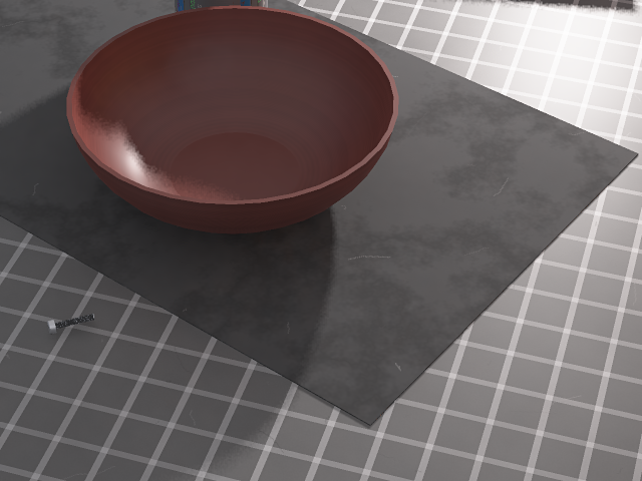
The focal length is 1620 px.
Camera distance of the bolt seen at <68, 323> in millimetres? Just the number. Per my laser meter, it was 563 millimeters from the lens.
563
